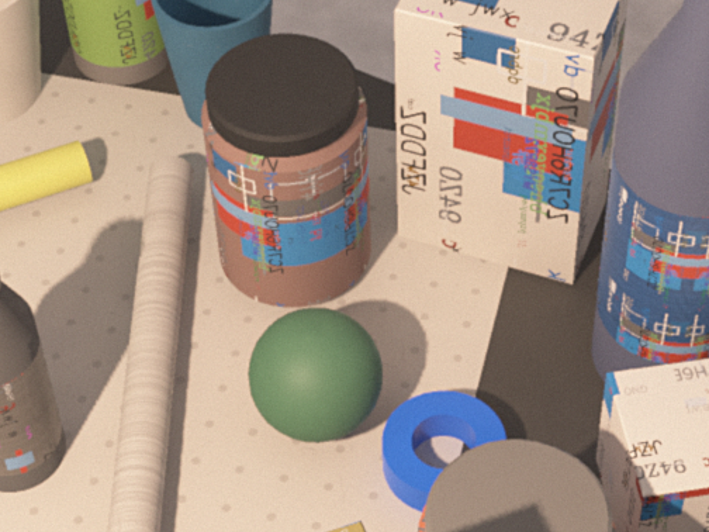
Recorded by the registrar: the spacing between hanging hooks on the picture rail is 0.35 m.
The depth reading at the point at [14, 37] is 1.019 m.
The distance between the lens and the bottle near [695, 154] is 0.783 m.
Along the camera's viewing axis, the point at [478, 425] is 0.902 m out.
